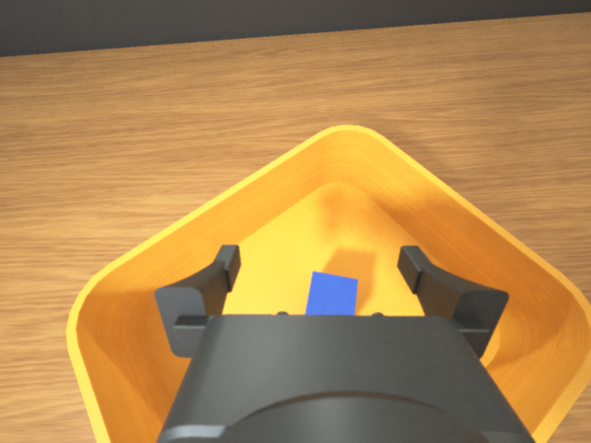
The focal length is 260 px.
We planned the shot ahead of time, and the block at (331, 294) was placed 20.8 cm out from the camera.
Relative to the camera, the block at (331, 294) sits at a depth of 20.8 cm.
